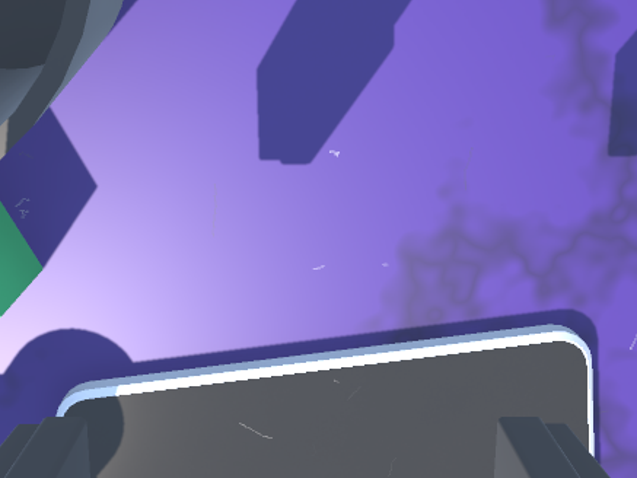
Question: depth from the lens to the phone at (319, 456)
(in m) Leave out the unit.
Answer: 0.216

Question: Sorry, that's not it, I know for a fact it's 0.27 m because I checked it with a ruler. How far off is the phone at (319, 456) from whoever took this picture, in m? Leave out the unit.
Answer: 0.27

